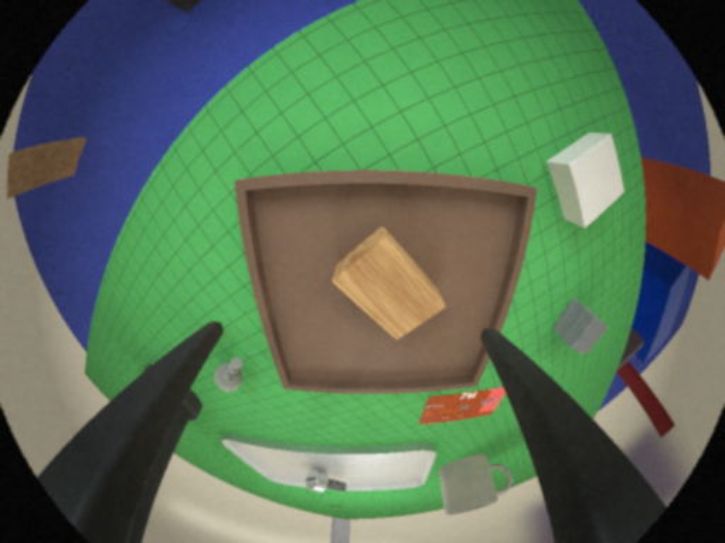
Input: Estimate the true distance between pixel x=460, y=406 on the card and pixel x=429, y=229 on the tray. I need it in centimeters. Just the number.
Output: 18.3
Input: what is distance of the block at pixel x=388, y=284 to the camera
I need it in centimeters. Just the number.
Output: 11.2
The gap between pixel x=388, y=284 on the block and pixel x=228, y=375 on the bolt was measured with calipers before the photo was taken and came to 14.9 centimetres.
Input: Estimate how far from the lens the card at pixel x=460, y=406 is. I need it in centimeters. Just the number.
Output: 19.6
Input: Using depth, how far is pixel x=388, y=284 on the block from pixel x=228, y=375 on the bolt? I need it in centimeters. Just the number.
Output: 14.9
